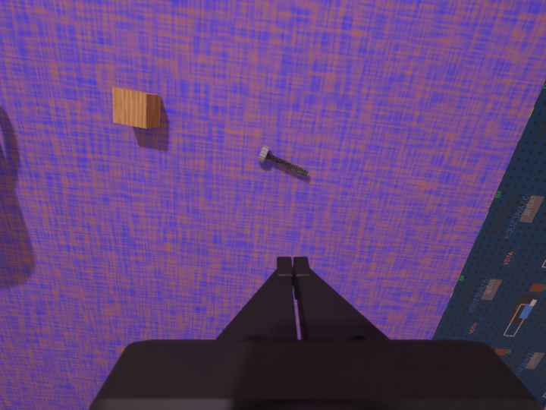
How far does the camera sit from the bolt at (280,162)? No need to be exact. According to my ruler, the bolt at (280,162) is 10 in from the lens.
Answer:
10 in
